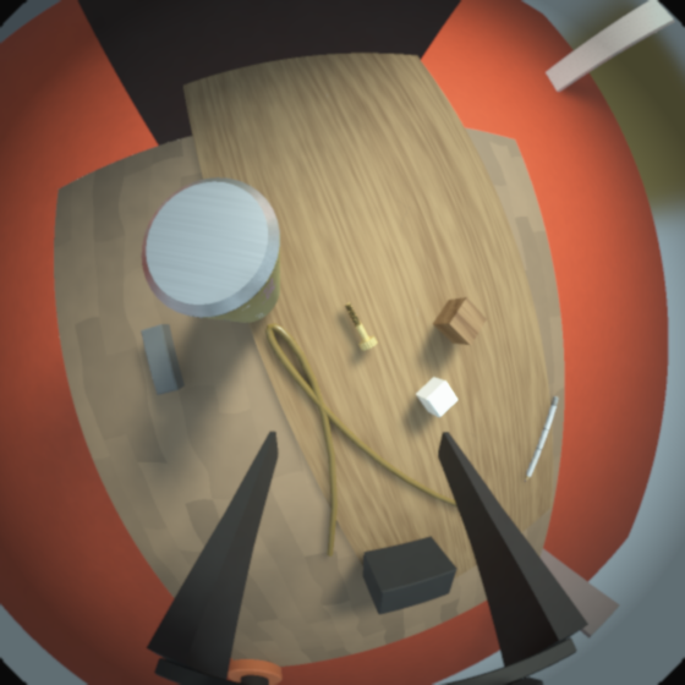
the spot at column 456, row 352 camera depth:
0.259 m
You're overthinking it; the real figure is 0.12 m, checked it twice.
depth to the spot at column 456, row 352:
0.12 m
